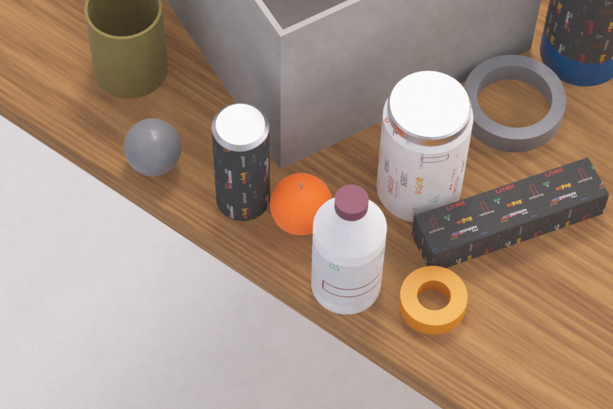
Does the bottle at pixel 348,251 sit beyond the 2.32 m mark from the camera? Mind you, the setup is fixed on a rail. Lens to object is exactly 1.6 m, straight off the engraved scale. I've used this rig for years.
No
